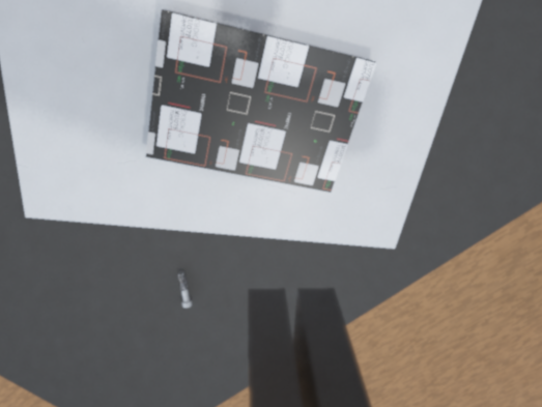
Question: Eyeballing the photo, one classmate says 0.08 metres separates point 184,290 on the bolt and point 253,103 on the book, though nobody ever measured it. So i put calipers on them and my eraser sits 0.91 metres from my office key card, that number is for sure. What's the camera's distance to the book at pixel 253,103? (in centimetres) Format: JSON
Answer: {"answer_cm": 32.1}

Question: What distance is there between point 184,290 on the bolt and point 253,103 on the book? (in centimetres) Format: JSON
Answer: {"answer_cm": 22.4}

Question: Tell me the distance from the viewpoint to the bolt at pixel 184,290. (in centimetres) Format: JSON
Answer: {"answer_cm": 41.6}

